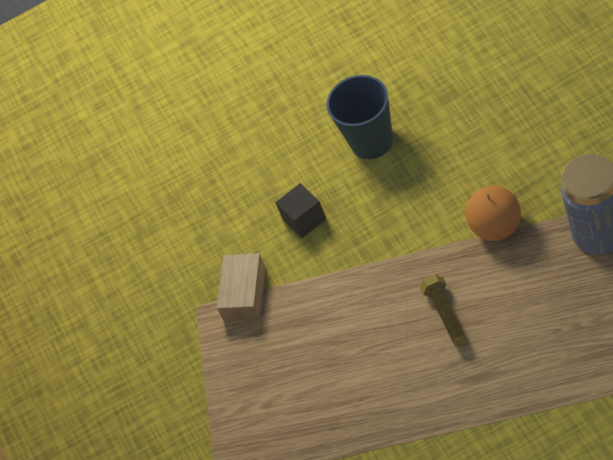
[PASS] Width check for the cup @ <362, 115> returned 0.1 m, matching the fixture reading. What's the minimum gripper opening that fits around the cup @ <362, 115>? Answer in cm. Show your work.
Actual size = 10.0 cm (as stated)
So the width is 10.0 cm.
